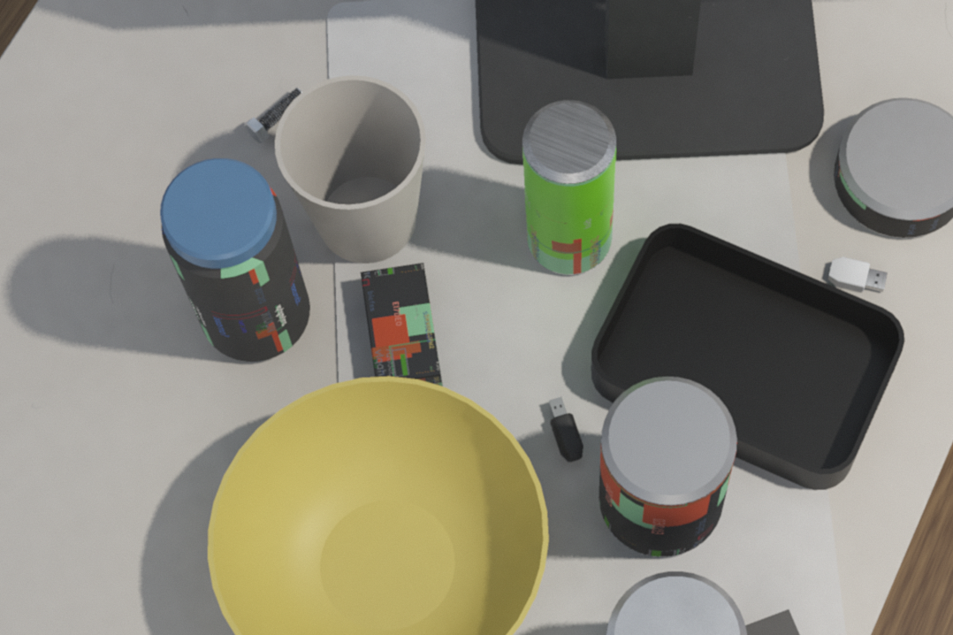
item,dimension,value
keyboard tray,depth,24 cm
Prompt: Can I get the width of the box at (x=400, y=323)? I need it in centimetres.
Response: approximately 3.9 centimeters

